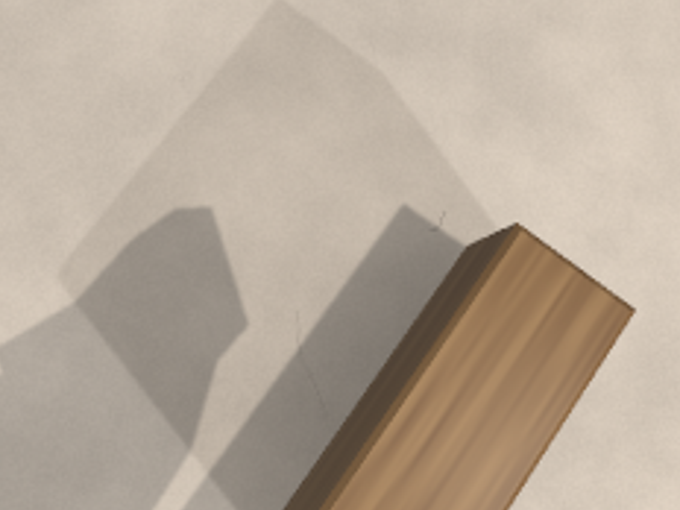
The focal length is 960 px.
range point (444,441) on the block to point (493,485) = 1.2 cm
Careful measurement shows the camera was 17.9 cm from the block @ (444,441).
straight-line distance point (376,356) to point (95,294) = 6.3 cm
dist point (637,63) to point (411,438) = 11.3 cm
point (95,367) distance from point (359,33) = 9.7 cm
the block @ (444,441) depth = 17.9 cm
